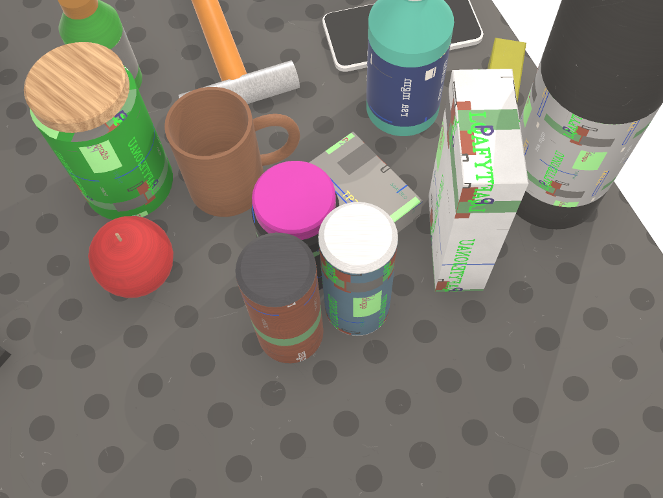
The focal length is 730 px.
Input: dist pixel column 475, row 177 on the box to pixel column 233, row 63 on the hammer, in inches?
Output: 12.7 inches
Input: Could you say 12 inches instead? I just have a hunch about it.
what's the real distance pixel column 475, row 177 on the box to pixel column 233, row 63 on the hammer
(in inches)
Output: 12.7 inches
